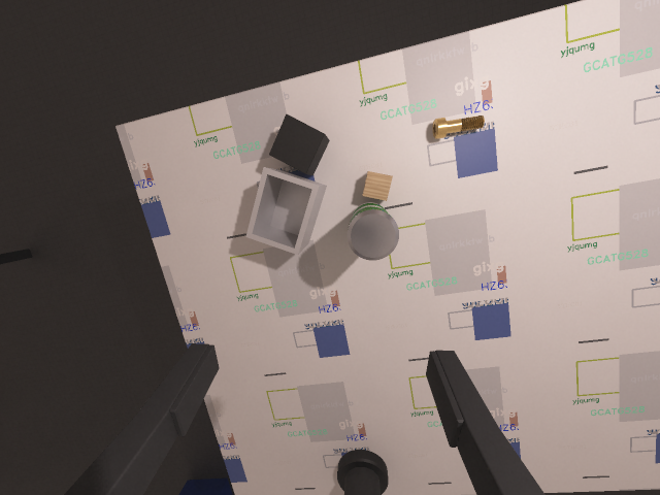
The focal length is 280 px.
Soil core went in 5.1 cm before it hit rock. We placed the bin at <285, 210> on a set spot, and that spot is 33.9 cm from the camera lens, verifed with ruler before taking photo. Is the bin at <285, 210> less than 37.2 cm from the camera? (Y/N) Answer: Y
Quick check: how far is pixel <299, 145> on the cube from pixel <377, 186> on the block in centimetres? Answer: 9.1 cm
